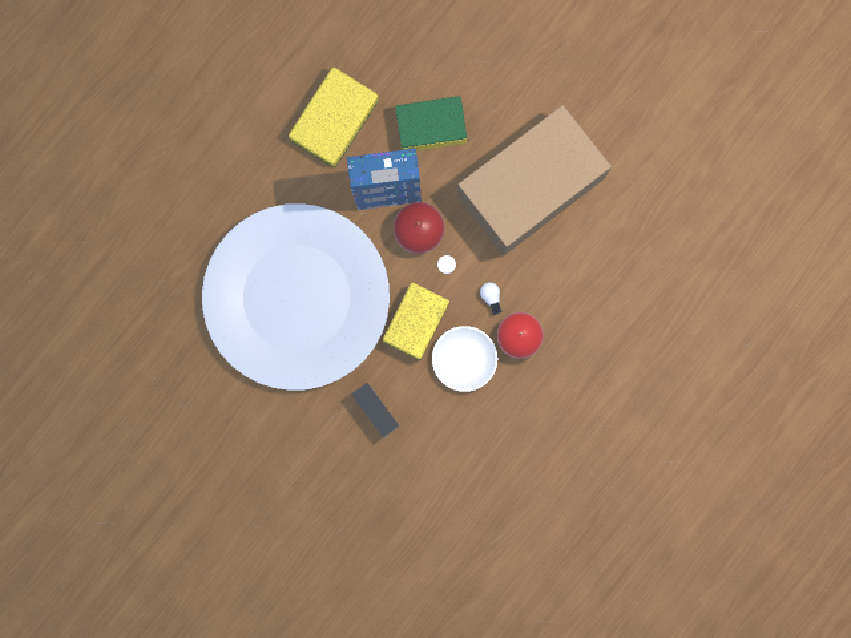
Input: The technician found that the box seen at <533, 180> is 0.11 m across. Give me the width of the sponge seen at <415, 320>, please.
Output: 0.06 m
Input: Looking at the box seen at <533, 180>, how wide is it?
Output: 0.11 m
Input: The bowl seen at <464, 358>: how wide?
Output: 0.08 m
